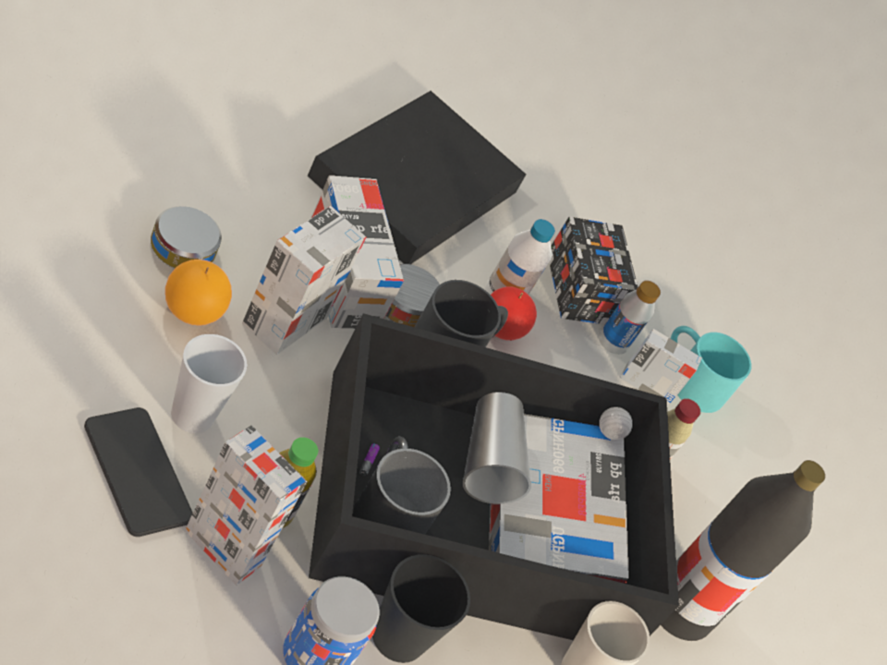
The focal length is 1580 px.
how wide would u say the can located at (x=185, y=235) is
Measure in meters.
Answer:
0.09
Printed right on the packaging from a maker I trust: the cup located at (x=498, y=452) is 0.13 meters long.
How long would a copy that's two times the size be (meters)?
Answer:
0.26
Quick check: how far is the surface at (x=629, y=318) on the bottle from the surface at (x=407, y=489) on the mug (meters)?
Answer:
0.43
